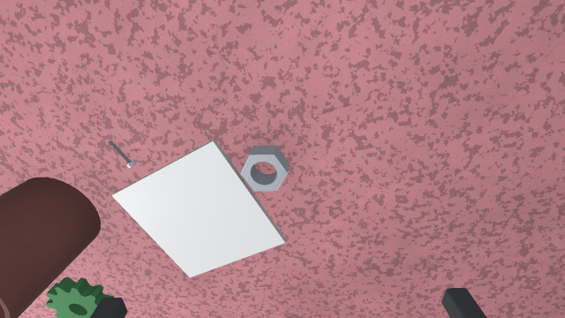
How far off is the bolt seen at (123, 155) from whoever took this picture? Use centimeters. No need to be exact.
19 centimeters
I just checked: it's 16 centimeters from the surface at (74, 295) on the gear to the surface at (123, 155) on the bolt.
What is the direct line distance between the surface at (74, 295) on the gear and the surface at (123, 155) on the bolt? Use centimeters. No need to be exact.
16 centimeters
